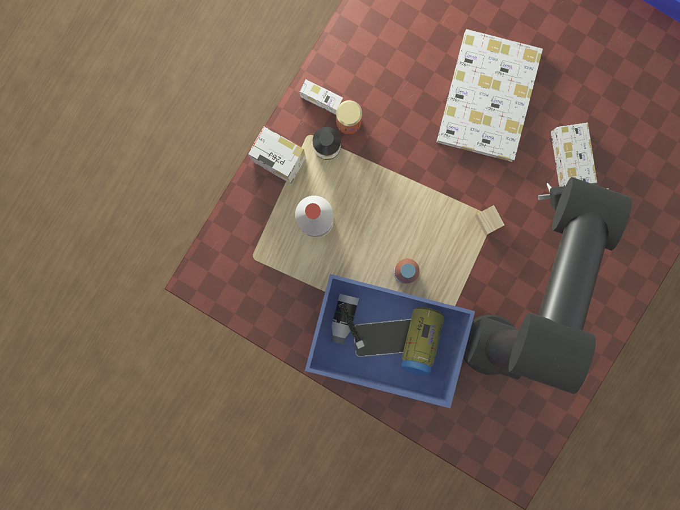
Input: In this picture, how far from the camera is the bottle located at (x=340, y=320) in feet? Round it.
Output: About 8 ft.
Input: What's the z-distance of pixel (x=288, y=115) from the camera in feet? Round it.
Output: About 9 ft.
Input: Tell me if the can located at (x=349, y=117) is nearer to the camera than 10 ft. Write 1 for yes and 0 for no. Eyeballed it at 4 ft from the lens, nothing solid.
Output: 1
